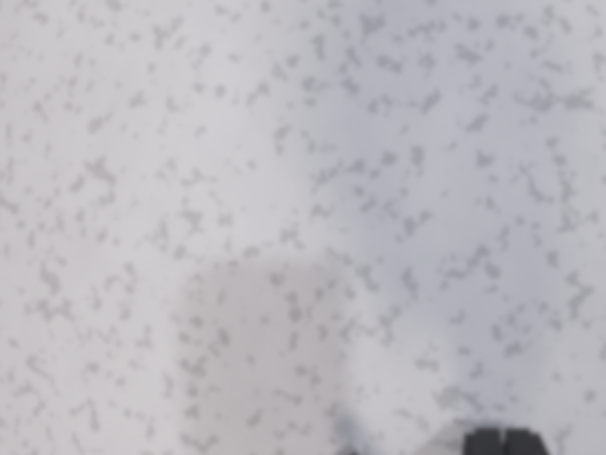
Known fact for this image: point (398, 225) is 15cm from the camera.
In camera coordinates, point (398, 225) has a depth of 15cm.
